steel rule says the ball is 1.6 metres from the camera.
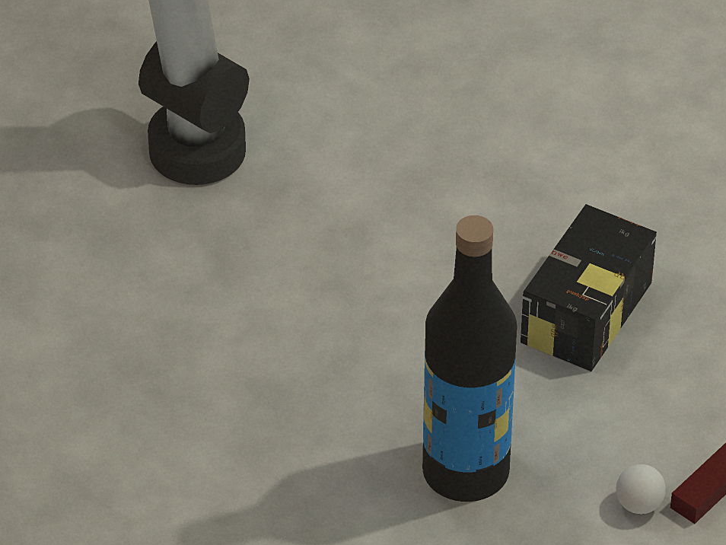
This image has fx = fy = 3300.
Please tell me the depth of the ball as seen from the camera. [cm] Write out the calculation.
Distance ≈ 160.0 cm (as stated)
Answer: 160.0 cm
